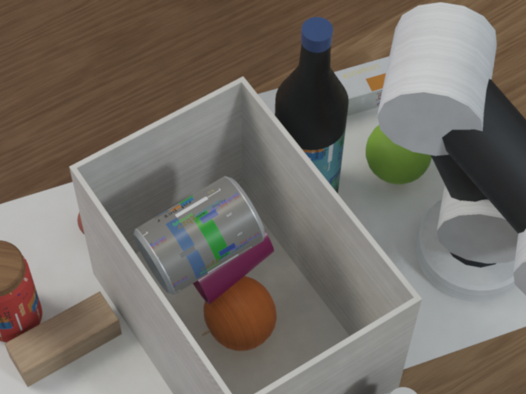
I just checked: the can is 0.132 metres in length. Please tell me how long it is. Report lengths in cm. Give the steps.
Physical size ≈ 13.2 cm (given)
So the length is 13.2 cm.
